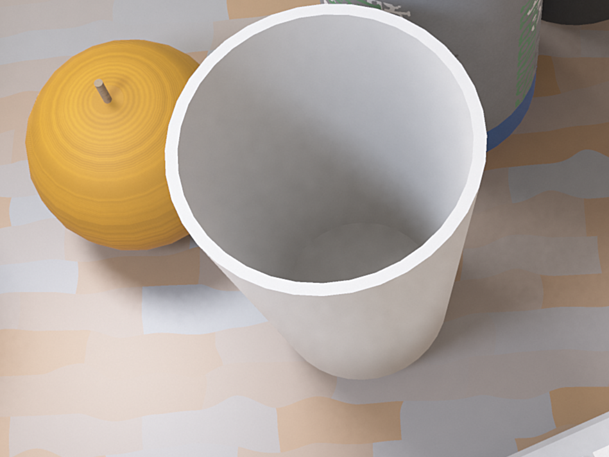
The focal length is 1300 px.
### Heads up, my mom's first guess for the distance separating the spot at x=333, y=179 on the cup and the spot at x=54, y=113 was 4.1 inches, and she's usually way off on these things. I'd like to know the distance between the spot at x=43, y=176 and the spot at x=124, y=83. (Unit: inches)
About 1.5 inches

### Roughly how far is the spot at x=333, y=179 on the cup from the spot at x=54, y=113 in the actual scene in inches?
About 3.3 inches

